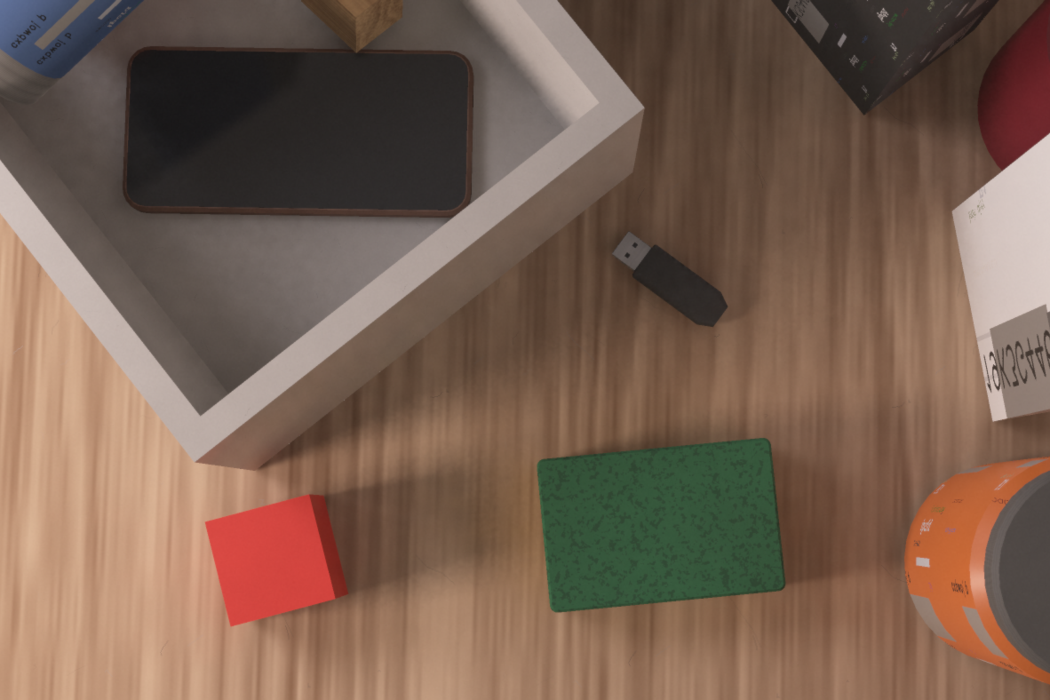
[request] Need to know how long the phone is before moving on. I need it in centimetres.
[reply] 14.4 cm
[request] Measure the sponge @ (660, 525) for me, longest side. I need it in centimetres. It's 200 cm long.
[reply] Roughly 9.2 cm. The 200 cm figure must have the wrong number or unit.
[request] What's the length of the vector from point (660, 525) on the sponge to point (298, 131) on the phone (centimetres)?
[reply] 22 cm
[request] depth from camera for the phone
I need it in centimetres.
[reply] 74.4 cm
